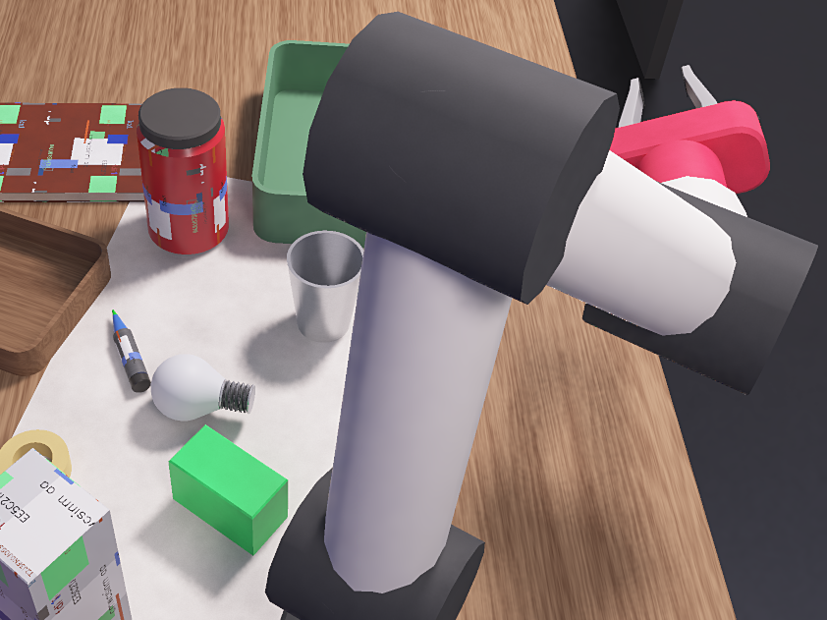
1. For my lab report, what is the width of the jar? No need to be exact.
Around 8 cm, I'd say.
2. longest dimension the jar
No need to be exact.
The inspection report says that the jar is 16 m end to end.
It looks closer to 16 cm, so I'd double-check that 16 m.
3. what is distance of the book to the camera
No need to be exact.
The depth is 117 cm.
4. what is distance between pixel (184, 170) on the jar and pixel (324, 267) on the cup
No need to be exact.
It's about 16 cm.
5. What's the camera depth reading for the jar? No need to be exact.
Roughly 101 cm.
